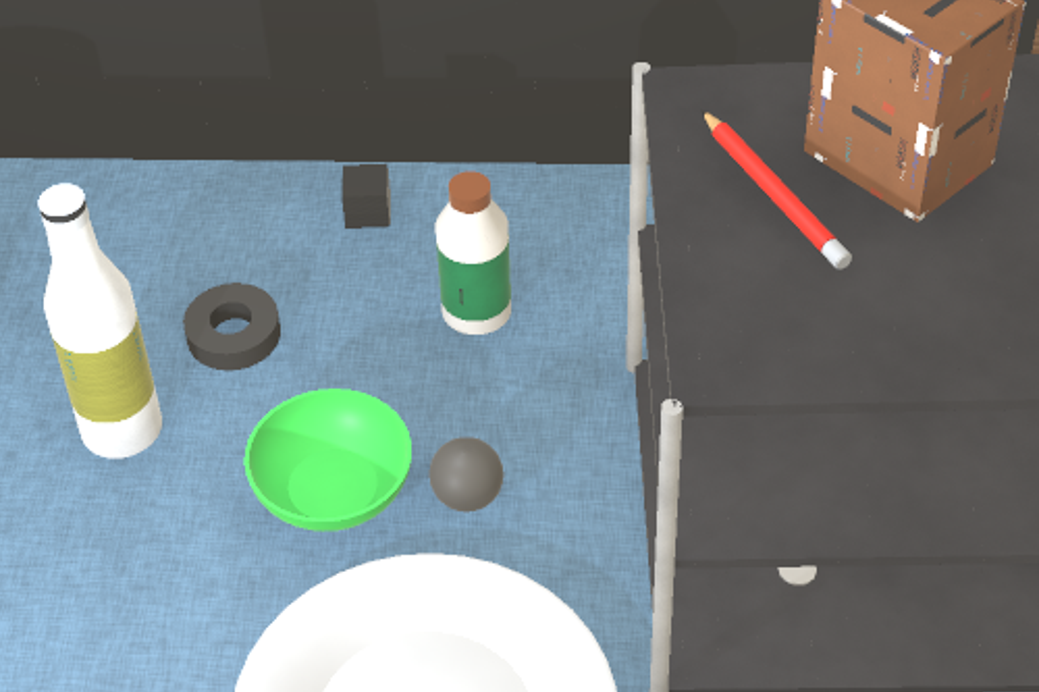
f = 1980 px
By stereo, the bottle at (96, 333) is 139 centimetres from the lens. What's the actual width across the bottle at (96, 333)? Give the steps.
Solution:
Distance from the camera: about 139.0 cm (as stated)
Edges: (49, 331), (136, 310)
Apparent size = sqrt((136 - 49)^2 + (331 - 310)^2) = 89 px
Physical size = distance from the camera * apparent size / focal length = 139.0 * 89 / 1980 = 6.2 cm
